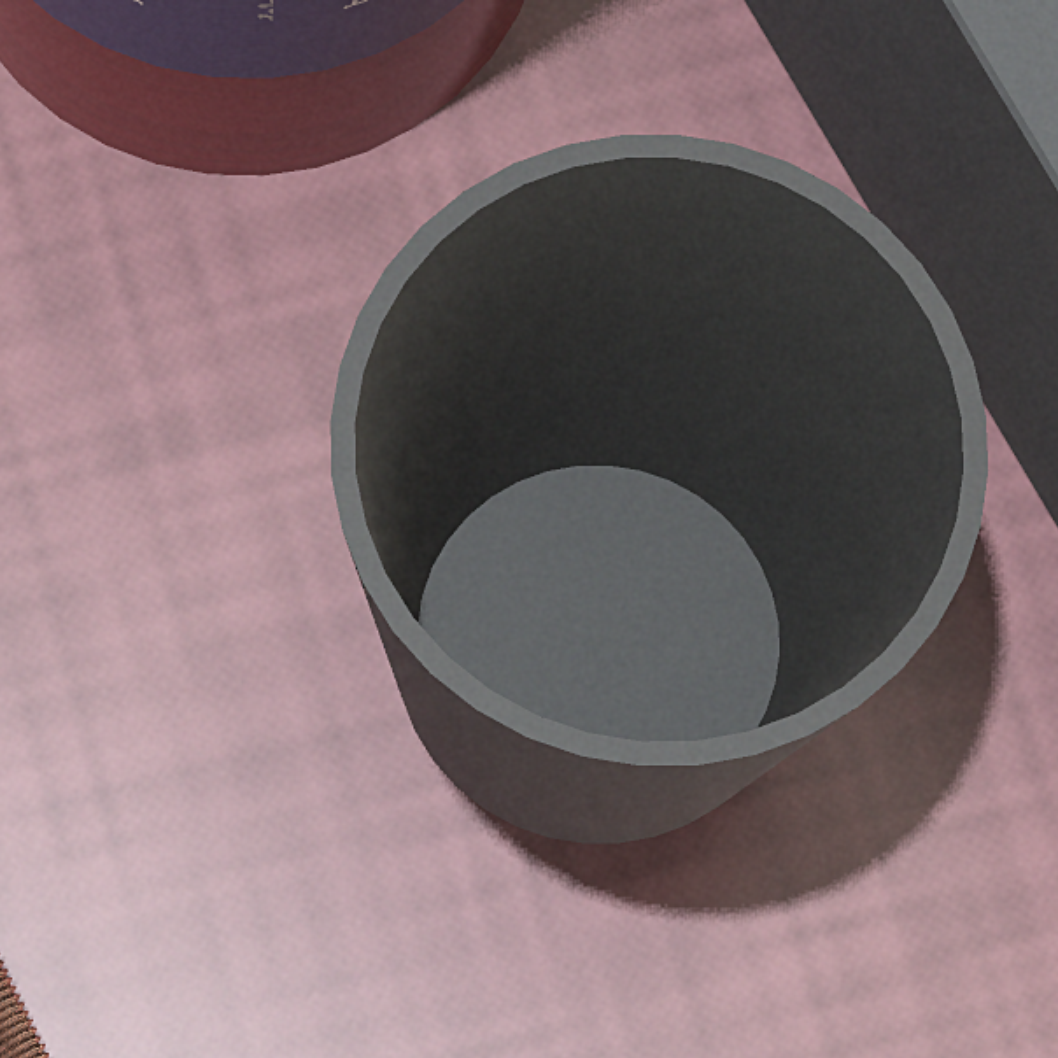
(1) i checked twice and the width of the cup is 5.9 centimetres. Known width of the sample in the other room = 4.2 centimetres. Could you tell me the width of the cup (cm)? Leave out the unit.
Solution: 5.9
